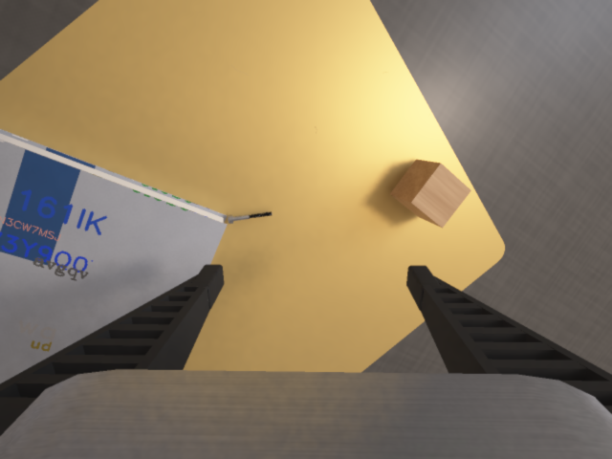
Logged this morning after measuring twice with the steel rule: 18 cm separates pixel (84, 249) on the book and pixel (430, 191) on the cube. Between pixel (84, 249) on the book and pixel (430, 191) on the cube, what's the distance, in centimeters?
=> 18 centimetres.
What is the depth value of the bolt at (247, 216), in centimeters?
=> 19.7 centimetres.
